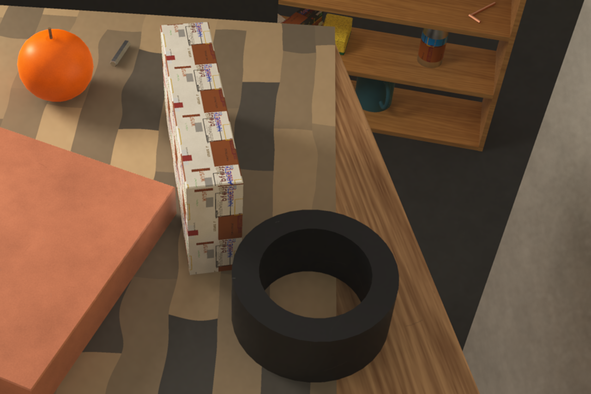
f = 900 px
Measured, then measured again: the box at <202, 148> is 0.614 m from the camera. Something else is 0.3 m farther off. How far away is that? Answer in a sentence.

It works out to 0.914 m.

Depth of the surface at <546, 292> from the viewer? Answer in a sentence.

That's 1.07 m.

